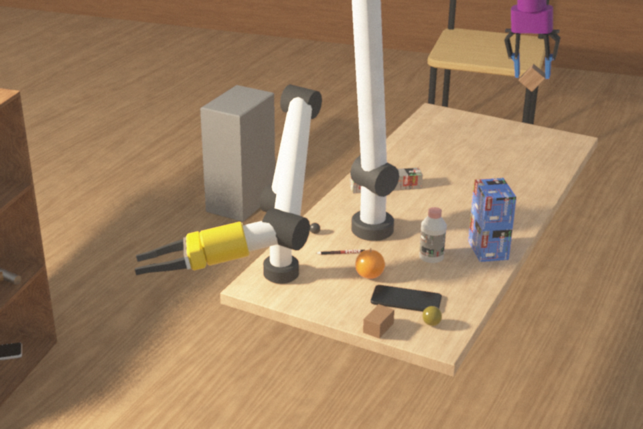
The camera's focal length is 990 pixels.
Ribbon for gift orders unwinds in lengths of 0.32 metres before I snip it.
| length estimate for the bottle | 0.13 metres |
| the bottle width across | 0.06 metres |
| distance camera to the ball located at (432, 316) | 1.97 metres |
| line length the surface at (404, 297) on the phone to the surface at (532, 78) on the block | 0.75 metres |
